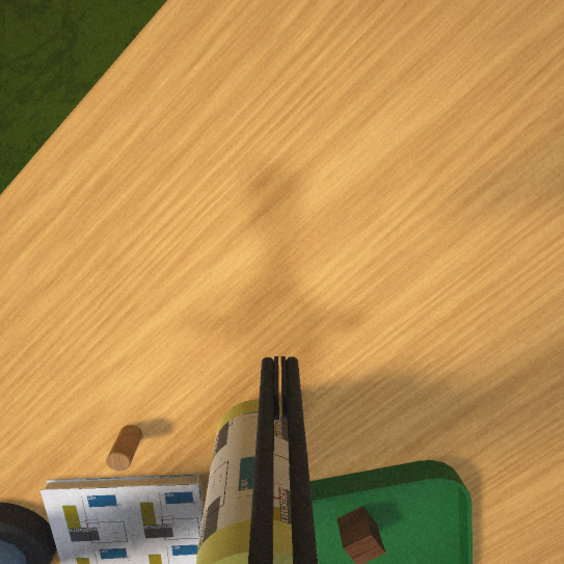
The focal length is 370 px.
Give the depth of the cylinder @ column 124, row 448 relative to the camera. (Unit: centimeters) approx. 28 cm
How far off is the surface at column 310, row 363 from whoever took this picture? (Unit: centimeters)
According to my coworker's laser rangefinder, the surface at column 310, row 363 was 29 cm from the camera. 29 cm
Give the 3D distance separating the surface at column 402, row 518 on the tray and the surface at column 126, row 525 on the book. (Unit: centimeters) approx. 25 cm
